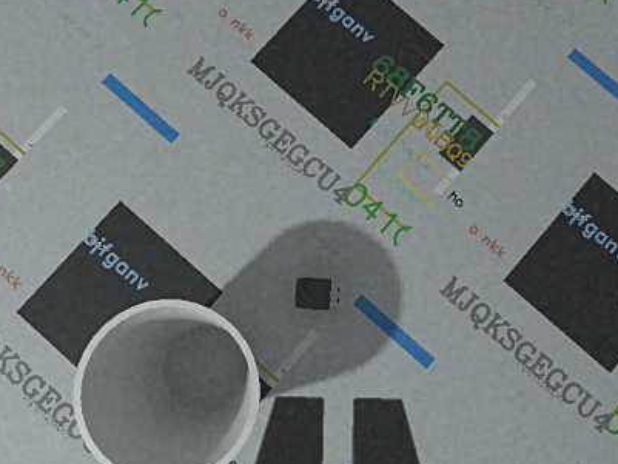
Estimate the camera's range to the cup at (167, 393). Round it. The camera depth at the cup at (167, 393) is 15 inches.
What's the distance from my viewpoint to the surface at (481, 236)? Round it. The camera depth at the surface at (481, 236) is 16 inches.
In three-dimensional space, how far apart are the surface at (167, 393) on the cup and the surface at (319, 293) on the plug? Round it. From the surface at (167, 393) on the cup to the surface at (319, 293) on the plug it is 4 inches.
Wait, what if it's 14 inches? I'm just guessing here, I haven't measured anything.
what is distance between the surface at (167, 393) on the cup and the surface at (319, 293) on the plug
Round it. A string stretched from the surface at (167, 393) on the cup to the surface at (319, 293) on the plug would measure 4 inches.
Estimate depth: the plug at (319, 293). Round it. Seen from the camera, the plug at (319, 293) lies at a depth of 15 inches.
